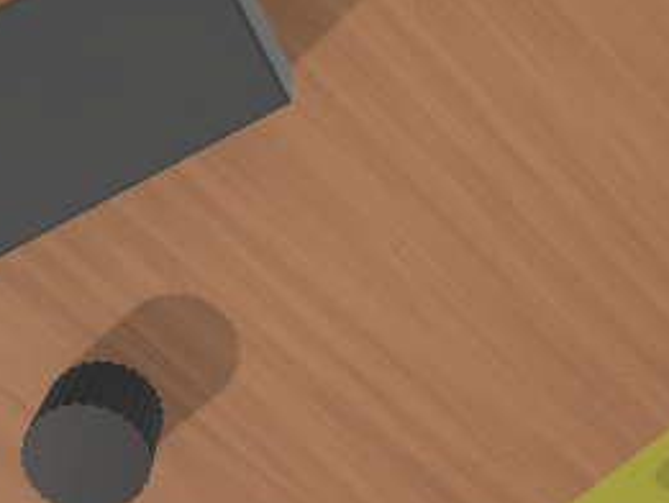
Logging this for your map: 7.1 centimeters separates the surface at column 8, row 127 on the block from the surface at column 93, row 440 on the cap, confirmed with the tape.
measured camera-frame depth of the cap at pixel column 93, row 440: 17.1 centimeters
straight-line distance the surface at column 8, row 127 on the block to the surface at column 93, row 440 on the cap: 7.1 centimeters
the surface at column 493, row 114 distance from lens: 17.4 centimeters
